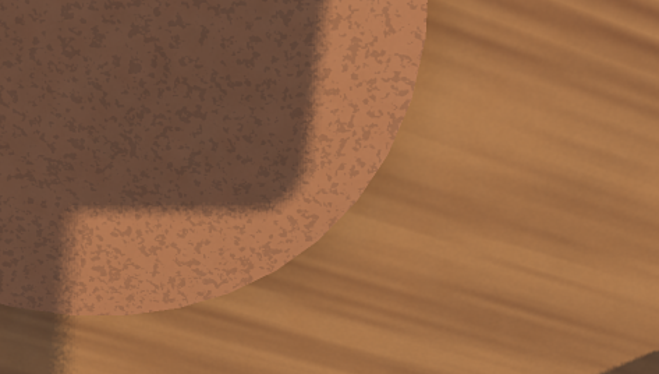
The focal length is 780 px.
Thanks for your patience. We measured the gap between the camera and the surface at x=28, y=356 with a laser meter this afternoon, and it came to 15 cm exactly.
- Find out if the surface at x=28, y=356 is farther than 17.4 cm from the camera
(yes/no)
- No
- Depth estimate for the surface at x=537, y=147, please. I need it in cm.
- 12.4 cm from the camera.
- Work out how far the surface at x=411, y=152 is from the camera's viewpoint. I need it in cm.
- 12.6 cm from the camera.
